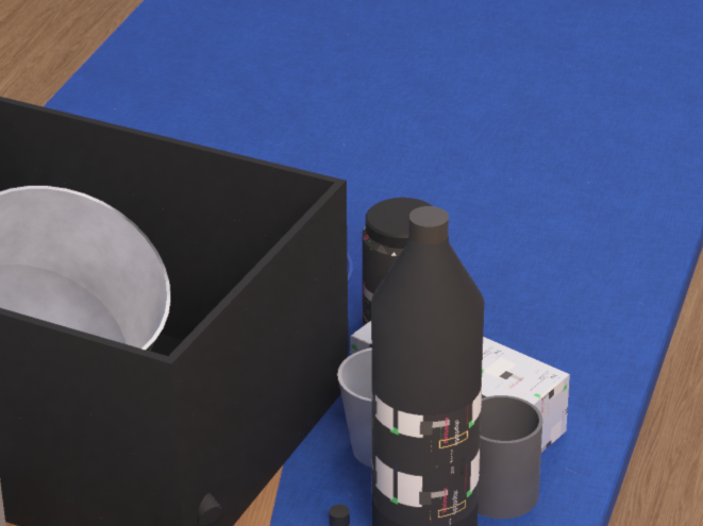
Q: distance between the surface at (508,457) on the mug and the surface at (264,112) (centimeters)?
75 centimetres.
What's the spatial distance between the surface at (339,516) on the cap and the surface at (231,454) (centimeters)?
11 centimetres.
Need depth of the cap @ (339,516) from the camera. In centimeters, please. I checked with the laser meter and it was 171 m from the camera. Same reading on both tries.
171 m can't be right. It looks like about 171 centimetres.
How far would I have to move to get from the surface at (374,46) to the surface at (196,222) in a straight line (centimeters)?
67 centimetres.
